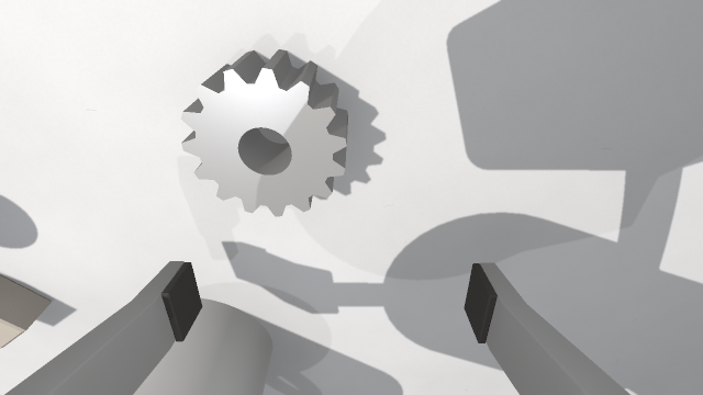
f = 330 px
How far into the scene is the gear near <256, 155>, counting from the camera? 94 millimetres
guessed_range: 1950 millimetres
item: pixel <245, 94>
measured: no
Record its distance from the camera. 77 millimetres
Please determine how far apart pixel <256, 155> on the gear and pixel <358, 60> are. 38 millimetres
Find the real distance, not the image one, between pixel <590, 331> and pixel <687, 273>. 47 millimetres
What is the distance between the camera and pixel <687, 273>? 136 millimetres
